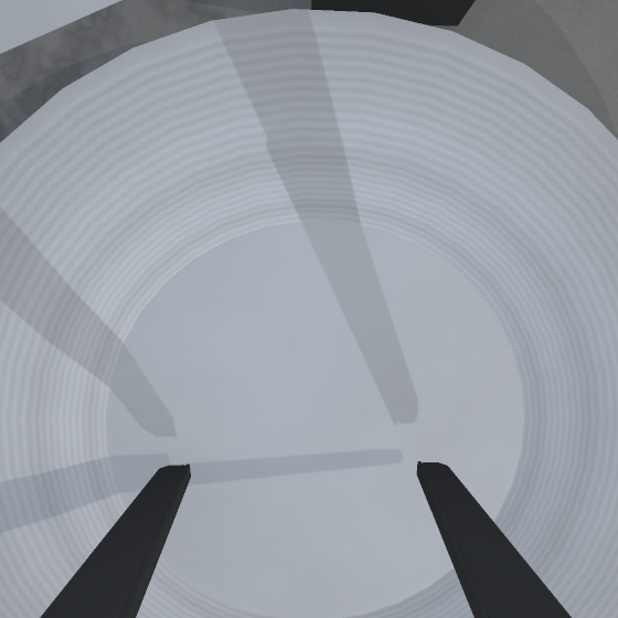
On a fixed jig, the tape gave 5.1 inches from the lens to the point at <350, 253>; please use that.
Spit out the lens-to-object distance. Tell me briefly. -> According to the information above, 5.1 inches.
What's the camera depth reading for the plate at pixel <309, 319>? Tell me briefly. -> Depth: 5.2 inches.
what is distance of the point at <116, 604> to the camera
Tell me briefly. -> 3.4 inches.
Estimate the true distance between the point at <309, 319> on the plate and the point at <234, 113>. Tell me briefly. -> Straight line: 2.6 inches.
